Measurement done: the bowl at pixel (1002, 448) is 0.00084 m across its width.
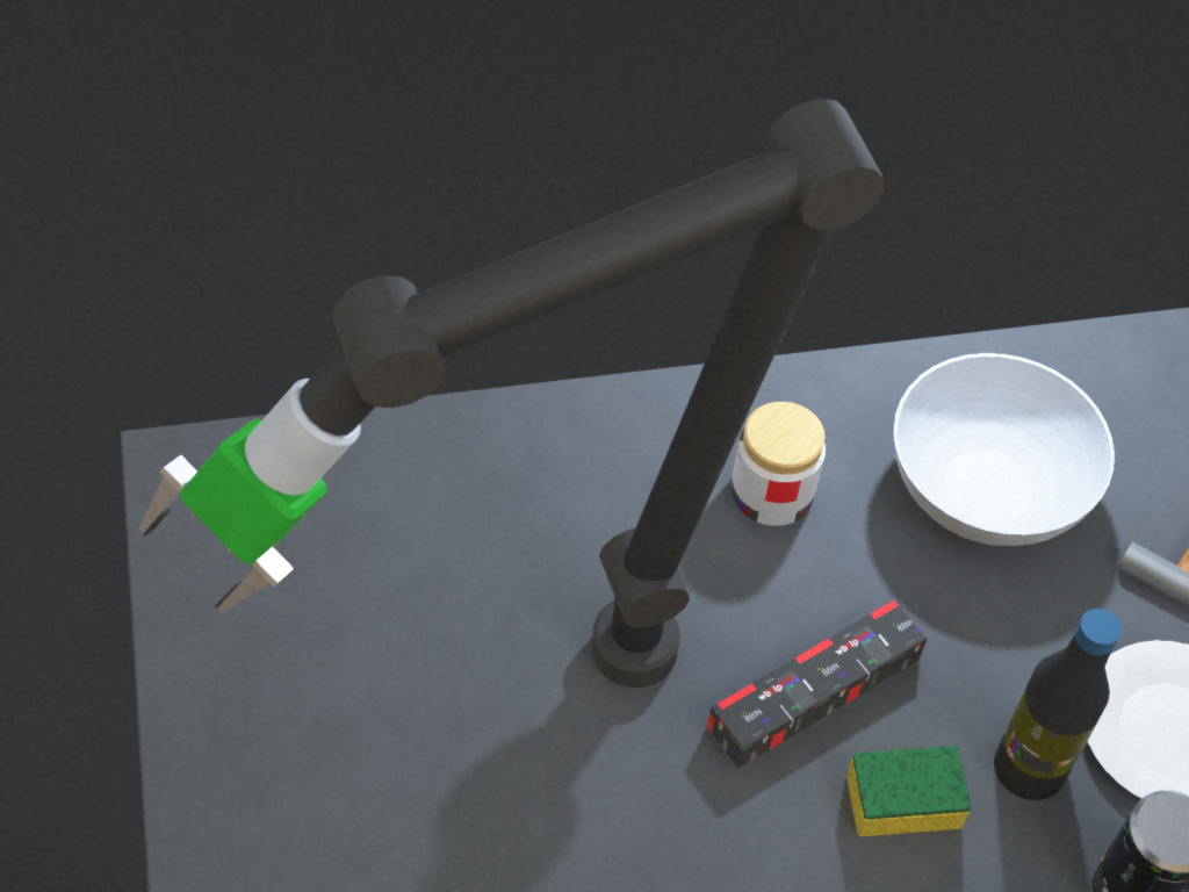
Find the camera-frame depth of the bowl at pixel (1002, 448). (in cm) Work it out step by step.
0.00084 m can't be right, so I'll go by the picture.
Physical size: about 18.8 cm
Opposite edges: (894, 449), (1112, 449)
Size in the image = 1112 - 894 = 218 px
Focal length: about 2040 px
Depth = focal length * physical size / size in the image = 2040 * 18.8 / 218 = 175.9 cm
